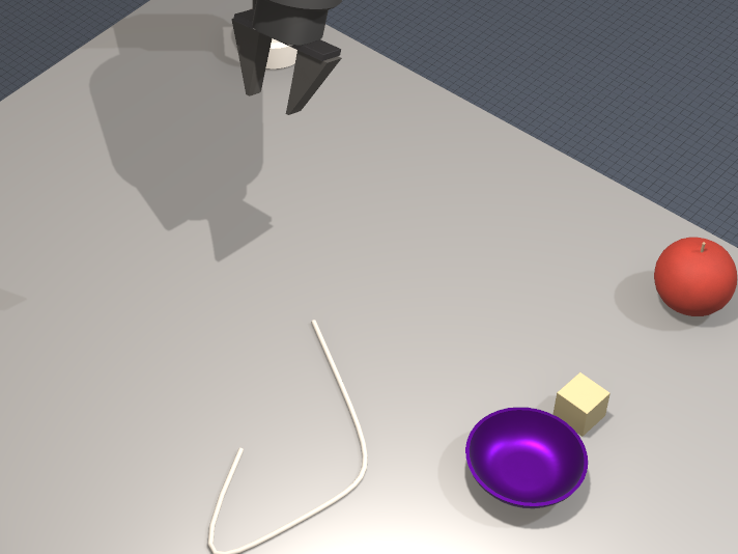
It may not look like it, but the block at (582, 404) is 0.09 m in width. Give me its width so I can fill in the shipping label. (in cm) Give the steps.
Real span ≈ 9.0 cm (as stated)
So the width is 9.0 cm.
